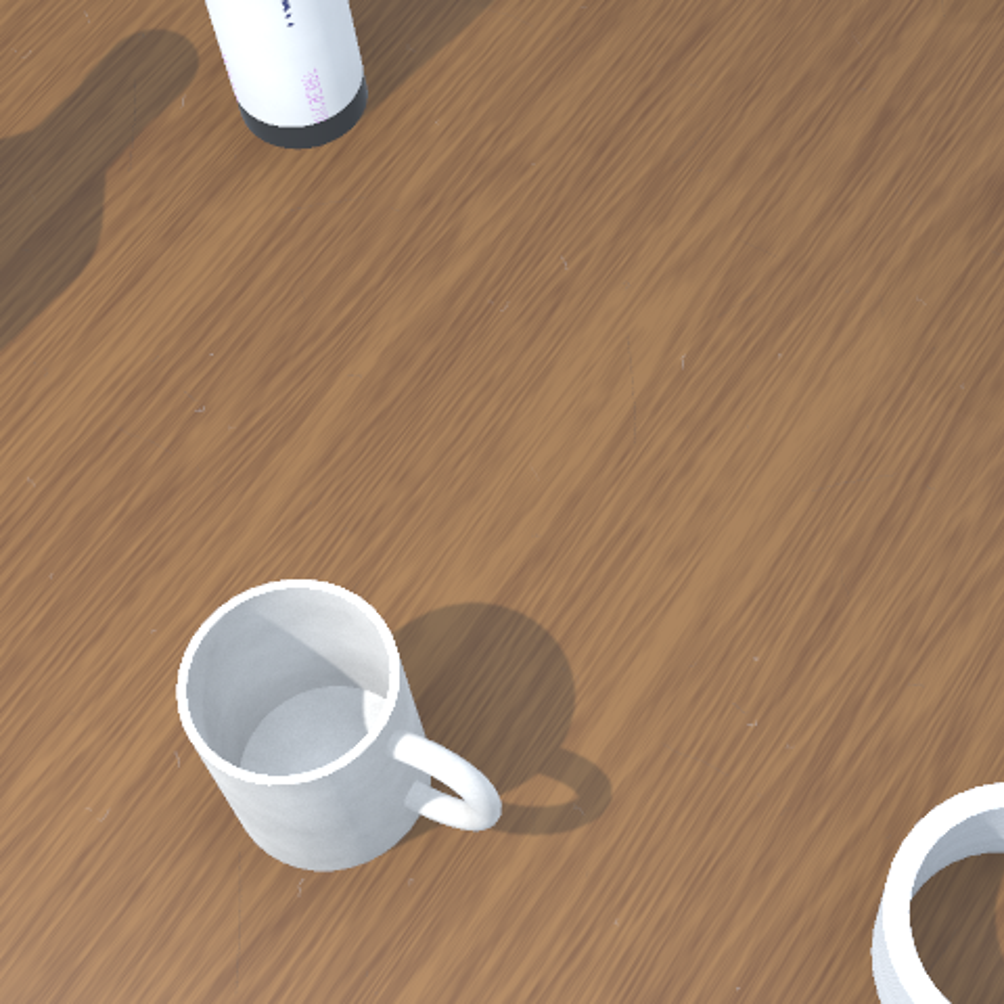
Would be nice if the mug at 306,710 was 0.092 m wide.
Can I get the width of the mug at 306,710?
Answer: Approximately 0.071 m
